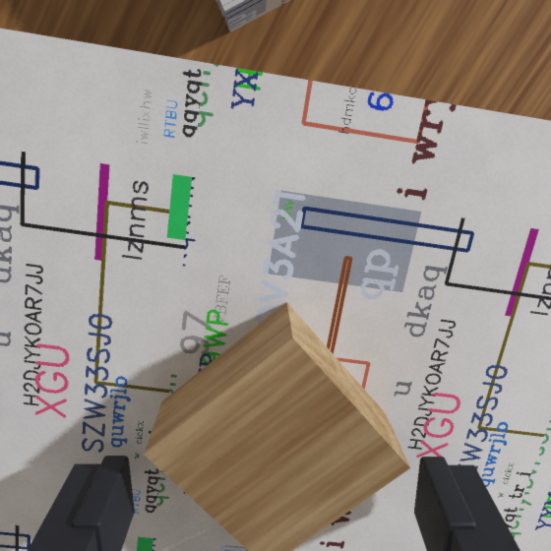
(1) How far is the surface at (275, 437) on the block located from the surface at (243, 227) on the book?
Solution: approximately 5.2 centimeters
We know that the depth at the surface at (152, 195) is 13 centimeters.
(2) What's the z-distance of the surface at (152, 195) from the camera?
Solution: 13 centimeters
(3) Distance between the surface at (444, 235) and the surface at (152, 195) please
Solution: approximately 7.7 centimeters
